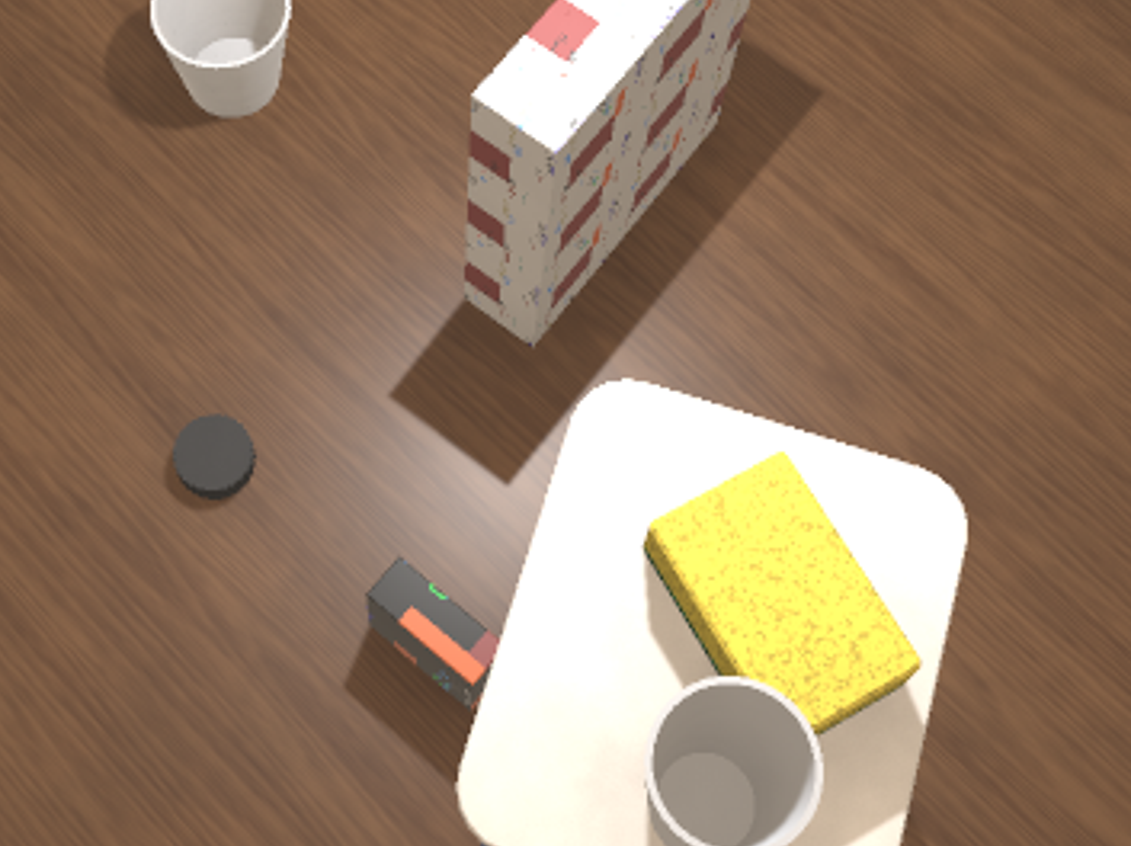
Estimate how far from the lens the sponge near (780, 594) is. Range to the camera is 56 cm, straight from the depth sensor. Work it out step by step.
Distance from the camera: about 56.0 cm (as stated)
So the depth is 56.0 cm.
